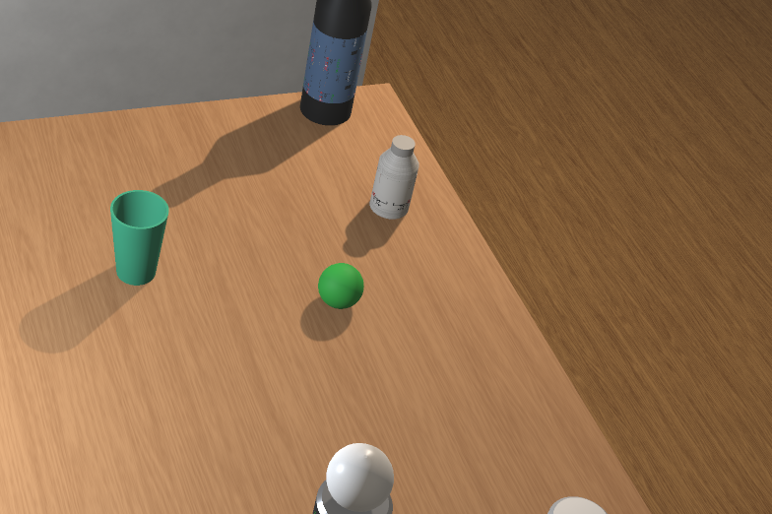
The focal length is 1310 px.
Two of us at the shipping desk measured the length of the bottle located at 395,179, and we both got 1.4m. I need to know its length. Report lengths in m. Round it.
I think there's been a mix-up: it looks like 0.1m, not 1.4m.

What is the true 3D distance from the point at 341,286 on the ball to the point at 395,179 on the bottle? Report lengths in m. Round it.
~0.2m

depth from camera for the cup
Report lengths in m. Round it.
~1.5m

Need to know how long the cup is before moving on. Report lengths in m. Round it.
~0.1m

